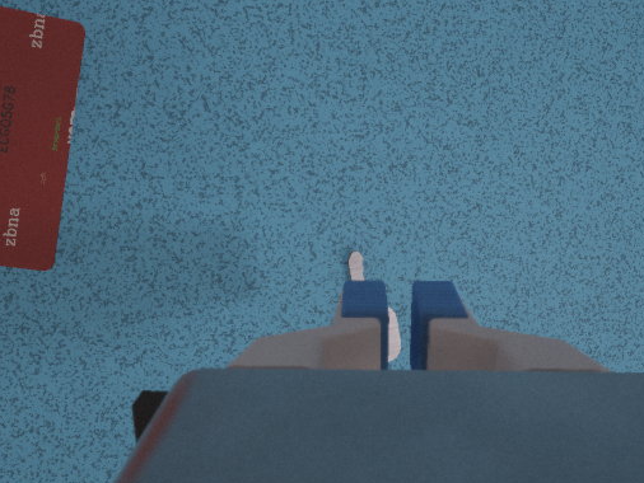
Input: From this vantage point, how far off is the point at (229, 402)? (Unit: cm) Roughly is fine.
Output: 8 centimetres
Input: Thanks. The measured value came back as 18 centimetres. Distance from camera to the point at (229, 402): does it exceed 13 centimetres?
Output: yes
